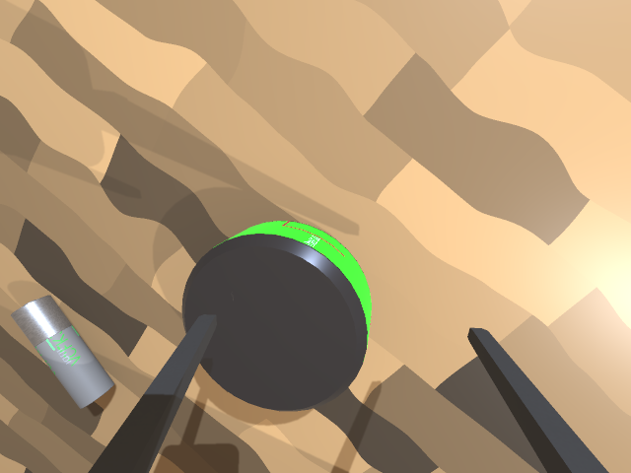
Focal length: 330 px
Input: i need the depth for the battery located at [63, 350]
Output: 198mm.
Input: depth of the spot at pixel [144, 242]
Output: 186mm.
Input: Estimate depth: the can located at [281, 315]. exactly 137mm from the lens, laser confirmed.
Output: 137mm.
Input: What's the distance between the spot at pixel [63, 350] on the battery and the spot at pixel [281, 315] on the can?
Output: 154mm.
